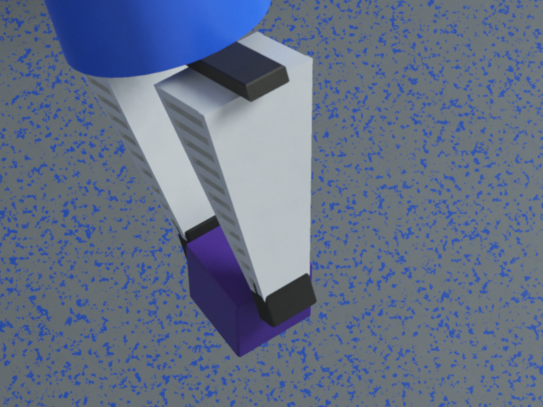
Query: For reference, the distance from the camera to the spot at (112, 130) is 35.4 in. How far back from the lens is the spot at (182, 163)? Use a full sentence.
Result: The camera is separated from the spot at (182, 163) by 24.2 in.
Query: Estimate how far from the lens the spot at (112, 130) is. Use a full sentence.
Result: Relative to the camera, the spot at (112, 130) sits at a depth of 35.4 in.
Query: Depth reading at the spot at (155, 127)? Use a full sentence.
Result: The spot at (155, 127) is at a depth of 23.7 in.
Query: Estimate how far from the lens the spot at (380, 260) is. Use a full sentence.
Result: The spot at (380, 260) has a depth from the camera of 34.2 in.
